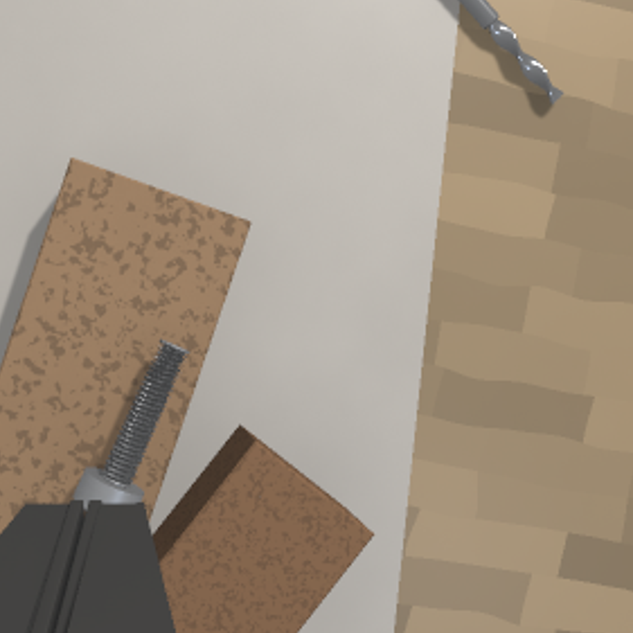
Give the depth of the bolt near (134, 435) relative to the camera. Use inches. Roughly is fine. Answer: 9 inches
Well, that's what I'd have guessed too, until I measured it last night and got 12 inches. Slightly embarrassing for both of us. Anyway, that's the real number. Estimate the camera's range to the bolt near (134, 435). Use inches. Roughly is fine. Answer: 12 inches
